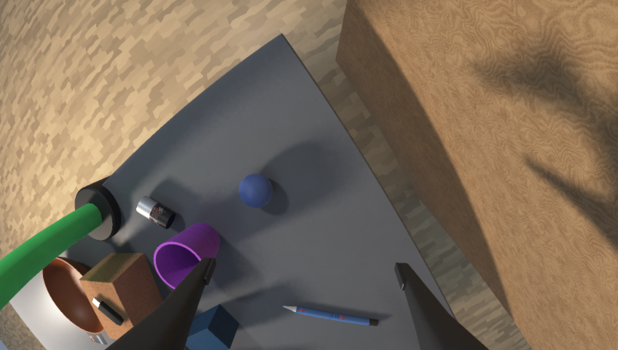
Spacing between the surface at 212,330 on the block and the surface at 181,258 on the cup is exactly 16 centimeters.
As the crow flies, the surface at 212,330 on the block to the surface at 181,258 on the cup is 16 centimeters.
